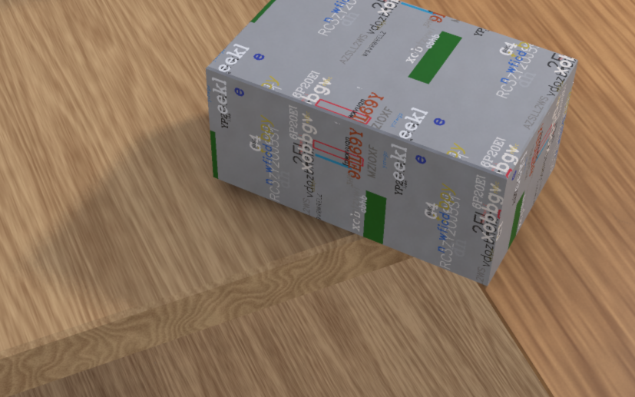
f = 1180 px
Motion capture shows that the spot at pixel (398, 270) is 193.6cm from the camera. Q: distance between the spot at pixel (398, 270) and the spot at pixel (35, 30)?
130.3cm
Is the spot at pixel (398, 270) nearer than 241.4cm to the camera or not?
Yes
